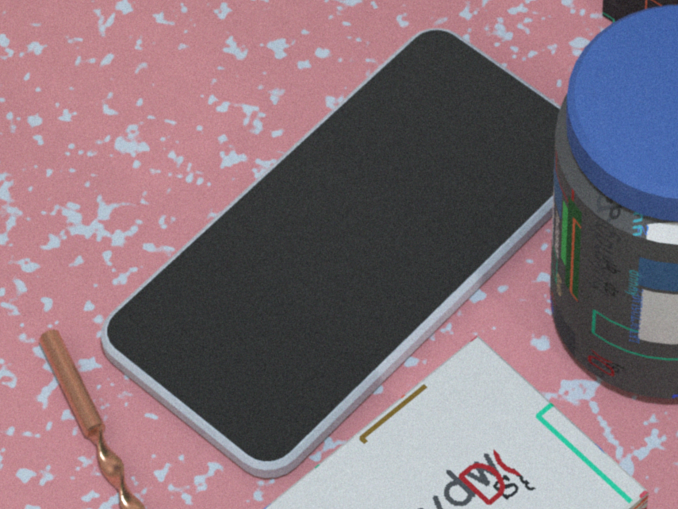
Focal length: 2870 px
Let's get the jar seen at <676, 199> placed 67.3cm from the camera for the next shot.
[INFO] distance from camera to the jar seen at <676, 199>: 76cm
